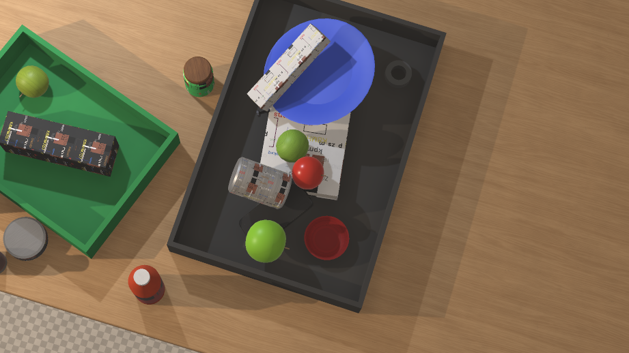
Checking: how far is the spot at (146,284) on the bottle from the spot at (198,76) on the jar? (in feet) 1.4 feet
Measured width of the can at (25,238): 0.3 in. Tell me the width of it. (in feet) It looks closer to 0.3 feet, so I'd double-check that 0.3 in.
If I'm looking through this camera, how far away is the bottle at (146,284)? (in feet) 7.3 feet
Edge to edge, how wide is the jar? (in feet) 0.2 feet
